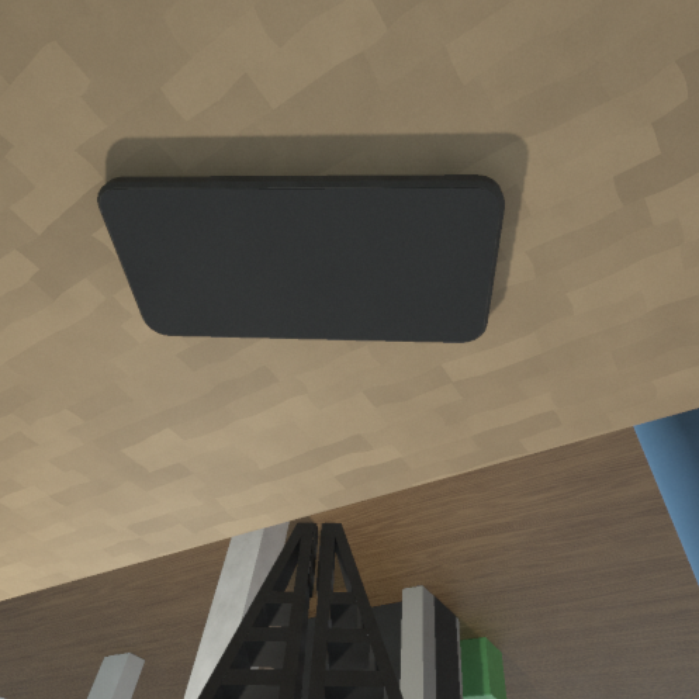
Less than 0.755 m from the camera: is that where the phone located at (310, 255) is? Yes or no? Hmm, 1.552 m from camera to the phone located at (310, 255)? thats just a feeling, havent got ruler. Yes.
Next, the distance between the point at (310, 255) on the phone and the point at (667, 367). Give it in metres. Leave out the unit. 0.163
